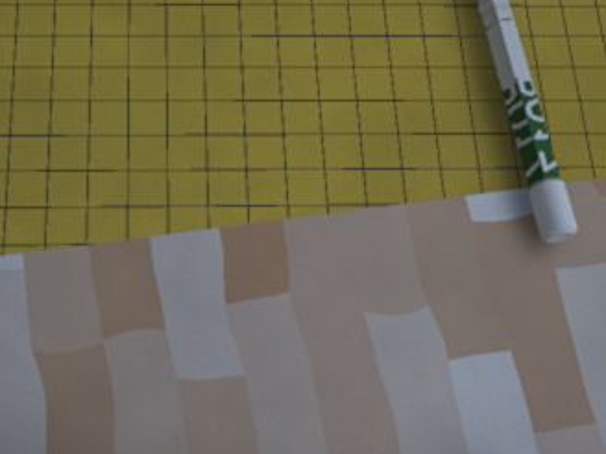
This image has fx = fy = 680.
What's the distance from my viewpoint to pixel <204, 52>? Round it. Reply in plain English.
About 19 cm.

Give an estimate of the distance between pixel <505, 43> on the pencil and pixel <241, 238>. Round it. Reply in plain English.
9 cm

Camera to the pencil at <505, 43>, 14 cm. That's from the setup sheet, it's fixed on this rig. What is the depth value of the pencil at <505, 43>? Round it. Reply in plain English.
It's 14 cm.

